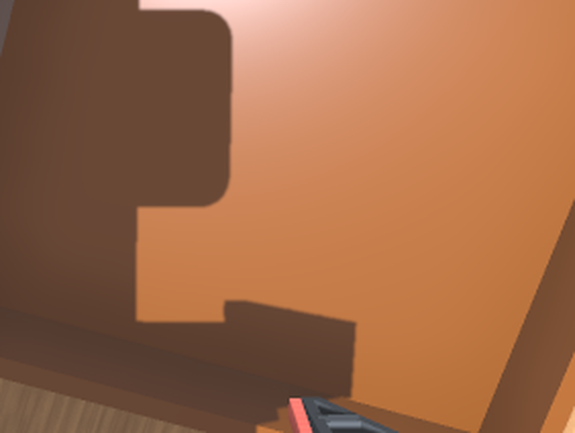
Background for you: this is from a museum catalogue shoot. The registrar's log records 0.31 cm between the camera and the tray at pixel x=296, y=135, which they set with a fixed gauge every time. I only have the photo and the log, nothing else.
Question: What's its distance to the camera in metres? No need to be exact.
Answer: That 0.31 cm doesn't fit this picture. I'd estimate 0.31 m.

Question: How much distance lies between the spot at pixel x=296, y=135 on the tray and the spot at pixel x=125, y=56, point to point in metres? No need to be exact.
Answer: Approx. 0.07 m

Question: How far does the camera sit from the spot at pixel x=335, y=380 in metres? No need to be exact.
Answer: Approx. 0.35 m

